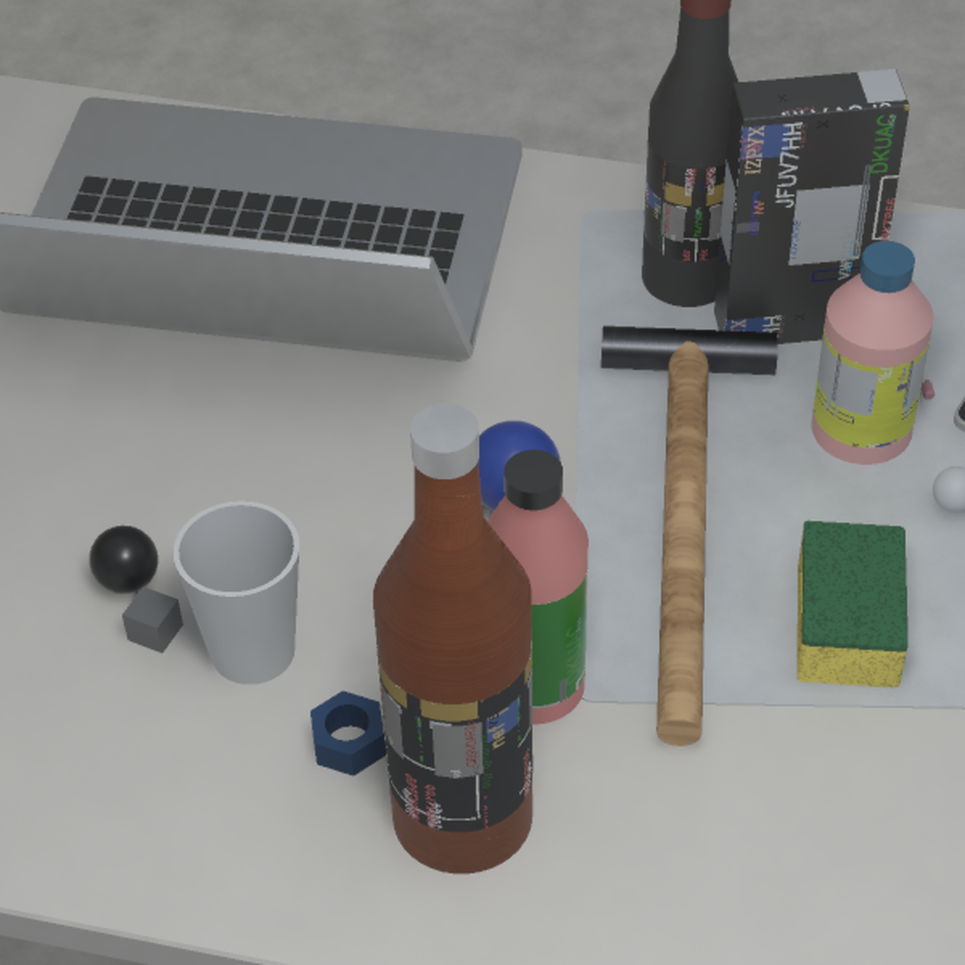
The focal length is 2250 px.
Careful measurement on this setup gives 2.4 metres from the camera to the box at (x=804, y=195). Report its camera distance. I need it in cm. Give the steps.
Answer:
Depth: about 240.0 cm (given)
So the depth is 240.0 cm.
